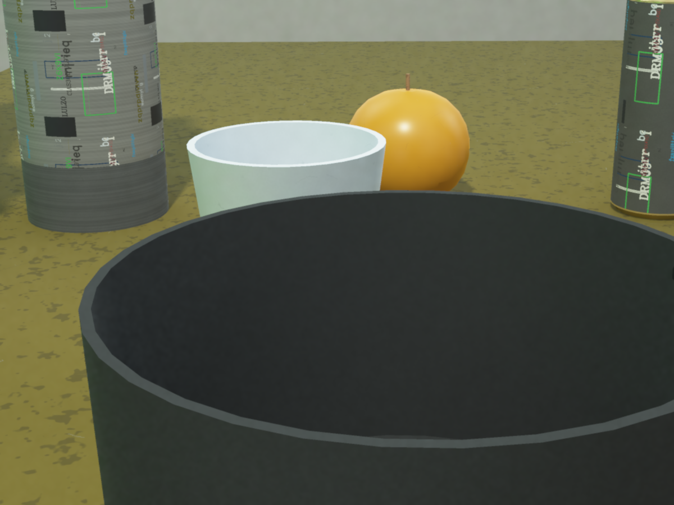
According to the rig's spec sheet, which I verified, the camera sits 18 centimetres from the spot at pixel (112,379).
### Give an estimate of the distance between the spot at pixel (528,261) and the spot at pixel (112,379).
13.5 centimetres

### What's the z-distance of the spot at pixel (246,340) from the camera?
27.9 centimetres

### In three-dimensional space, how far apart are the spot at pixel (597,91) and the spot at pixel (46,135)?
50.2 centimetres

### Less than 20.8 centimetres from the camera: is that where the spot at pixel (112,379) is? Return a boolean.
True

